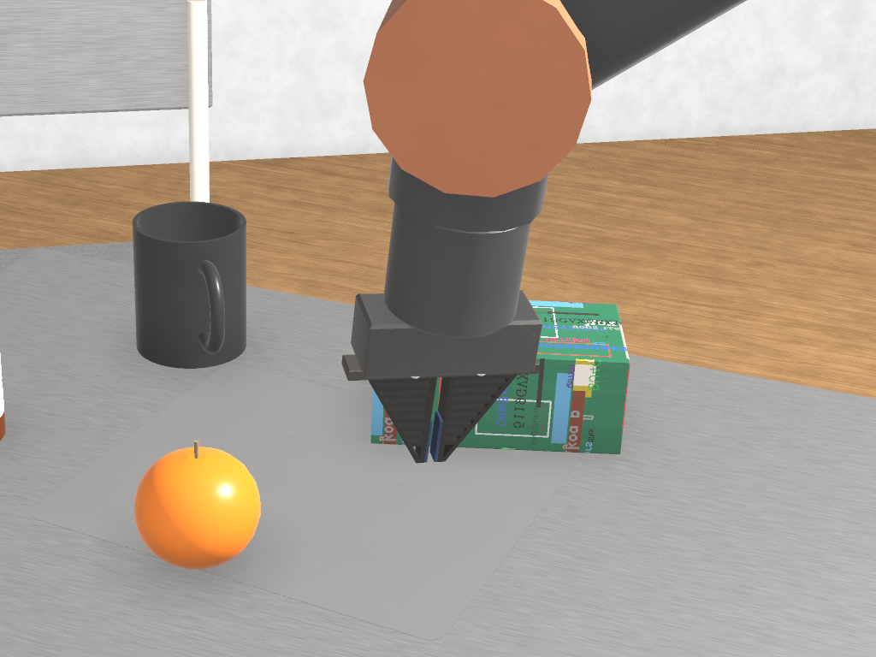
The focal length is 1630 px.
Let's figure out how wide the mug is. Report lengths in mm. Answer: approximately 76 mm
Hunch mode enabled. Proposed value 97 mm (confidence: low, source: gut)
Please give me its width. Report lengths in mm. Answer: approximately 76 mm
